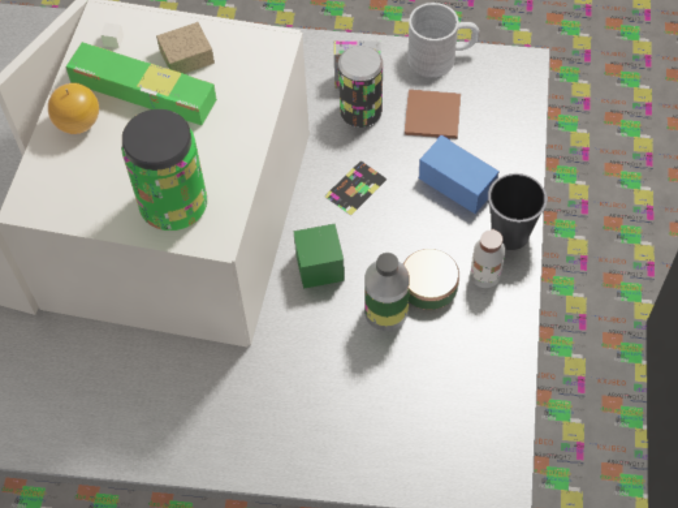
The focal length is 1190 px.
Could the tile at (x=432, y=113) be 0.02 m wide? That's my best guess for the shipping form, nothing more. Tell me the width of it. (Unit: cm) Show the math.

Depth: about 184.5 cm
Endpoints: (406, 112), (459, 116)
Size in the image = sqrt((459 - 406)^2 + (116 - 112)^2) = 53 px
Actual size = depth * size in the image / focal length = 184.5 * 53 / 1190 = 8.2 cm
